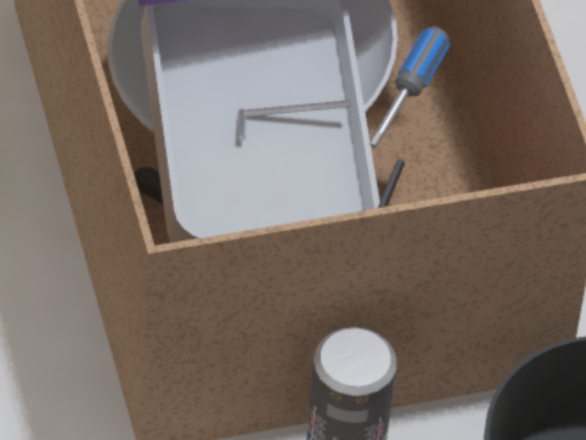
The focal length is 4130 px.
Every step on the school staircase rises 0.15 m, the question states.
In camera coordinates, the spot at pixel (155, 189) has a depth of 2.87 m.
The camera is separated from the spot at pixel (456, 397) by 2.79 m.
